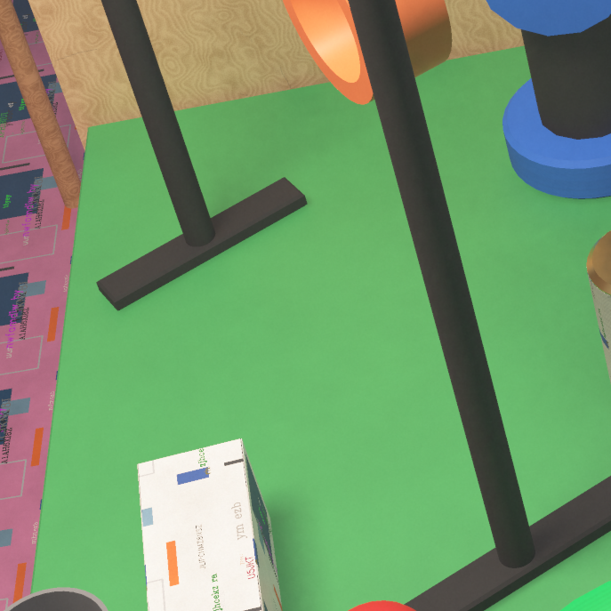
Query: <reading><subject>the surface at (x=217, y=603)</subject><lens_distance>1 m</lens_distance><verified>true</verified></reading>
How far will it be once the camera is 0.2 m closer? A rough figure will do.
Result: 0.8 m
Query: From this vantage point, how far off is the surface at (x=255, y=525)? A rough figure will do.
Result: 1 m
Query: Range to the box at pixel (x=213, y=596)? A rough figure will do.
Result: 1 m
